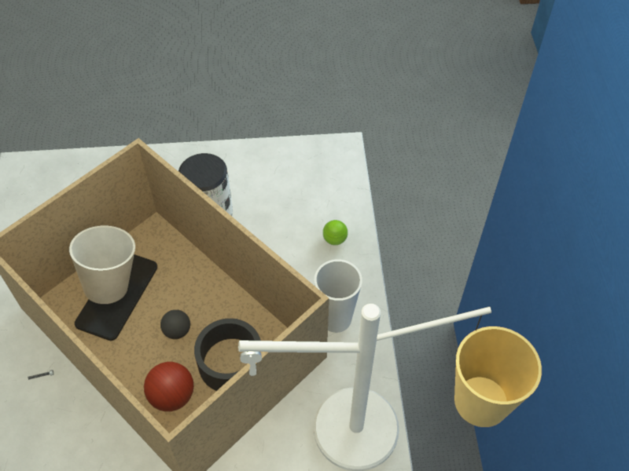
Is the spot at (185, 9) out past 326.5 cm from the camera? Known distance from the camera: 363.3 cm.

Yes.

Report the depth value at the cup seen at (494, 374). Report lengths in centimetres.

About 122.4 cm.

